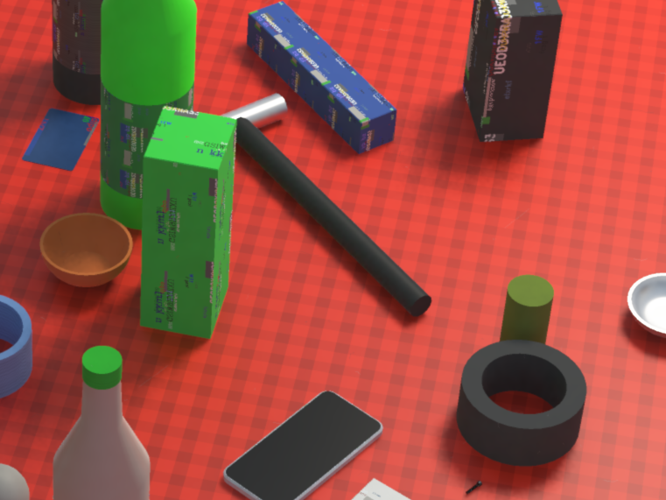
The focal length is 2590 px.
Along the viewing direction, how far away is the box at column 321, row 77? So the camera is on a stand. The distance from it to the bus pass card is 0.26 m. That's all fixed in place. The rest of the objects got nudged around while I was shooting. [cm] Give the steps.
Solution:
True span: about 5.7 cm
Opposite edges: (301, 97), (340, 56)
Span in the image = sqrt((340 - 301)^2 + (97 - 56)^2) = 57 px
Distance from the camera = focal length * true span / span in the image = 2590 * 5.7 / 57 = 259.0 cm
